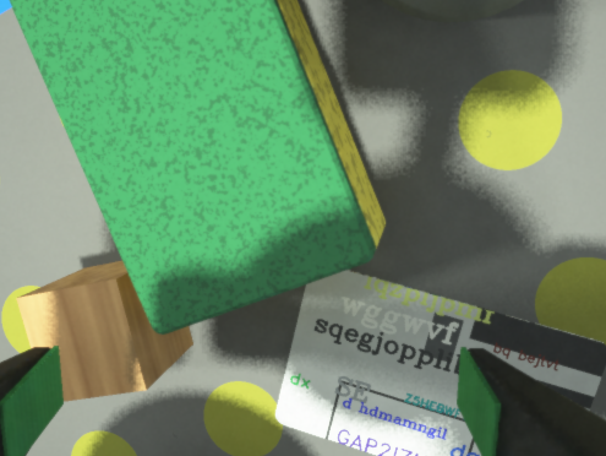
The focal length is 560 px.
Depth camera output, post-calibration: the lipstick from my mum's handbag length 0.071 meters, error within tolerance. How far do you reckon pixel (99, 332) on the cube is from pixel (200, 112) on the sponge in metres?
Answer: approx. 0.067 meters
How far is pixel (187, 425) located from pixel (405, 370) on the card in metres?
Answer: approx. 0.075 meters
